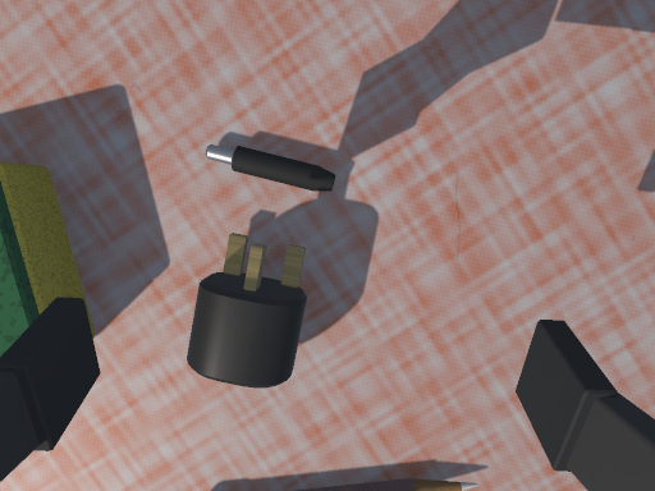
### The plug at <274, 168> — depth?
Roughly 16.8 centimetres

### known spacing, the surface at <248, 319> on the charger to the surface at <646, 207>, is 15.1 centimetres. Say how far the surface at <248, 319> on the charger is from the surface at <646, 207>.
15.1 centimetres

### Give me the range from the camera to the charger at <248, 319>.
Roughly 14.8 centimetres

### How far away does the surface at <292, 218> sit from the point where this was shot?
Roughly 17.9 centimetres

